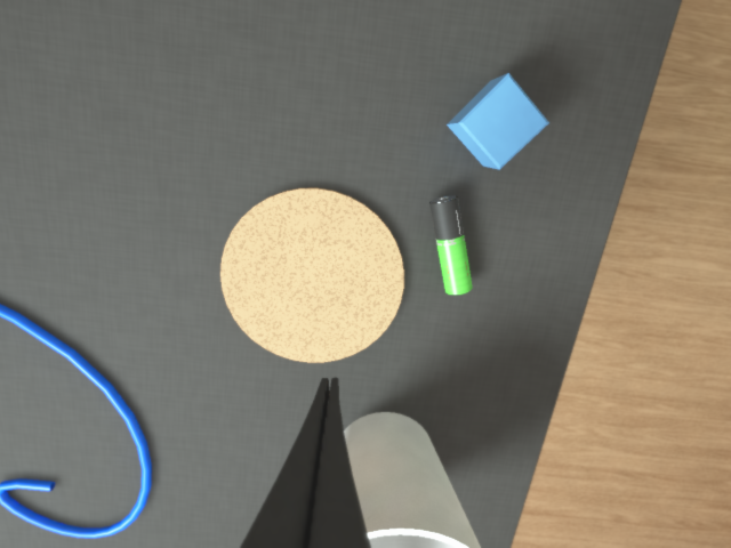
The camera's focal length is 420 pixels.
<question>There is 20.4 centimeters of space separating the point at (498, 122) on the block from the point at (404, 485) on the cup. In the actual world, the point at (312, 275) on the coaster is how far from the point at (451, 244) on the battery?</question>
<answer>9.2 centimeters</answer>
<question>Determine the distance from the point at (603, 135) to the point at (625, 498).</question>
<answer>203 centimeters</answer>
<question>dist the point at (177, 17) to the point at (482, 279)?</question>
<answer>24.1 centimeters</answer>
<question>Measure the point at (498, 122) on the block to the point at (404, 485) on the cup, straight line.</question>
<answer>20.4 centimeters</answer>
